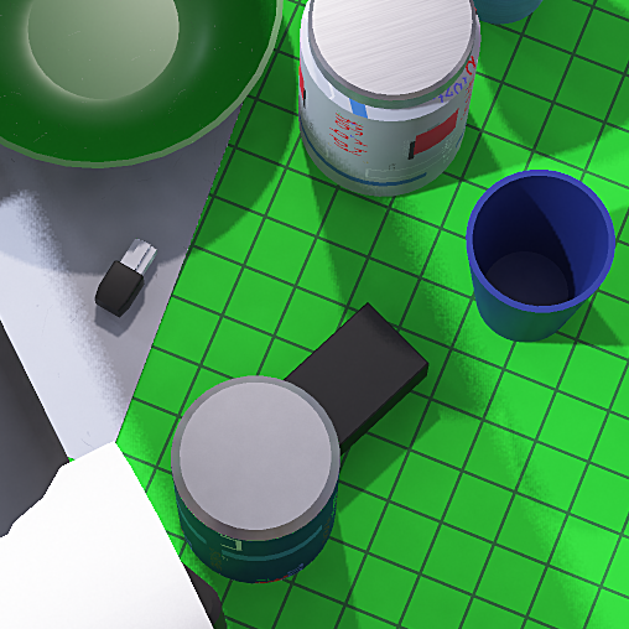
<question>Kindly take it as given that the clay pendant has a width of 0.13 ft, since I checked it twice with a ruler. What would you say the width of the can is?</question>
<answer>Roughly 0.2 ft</answer>
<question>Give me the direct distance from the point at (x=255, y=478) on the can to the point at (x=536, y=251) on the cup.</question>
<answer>Roughly 0.7 ft</answer>
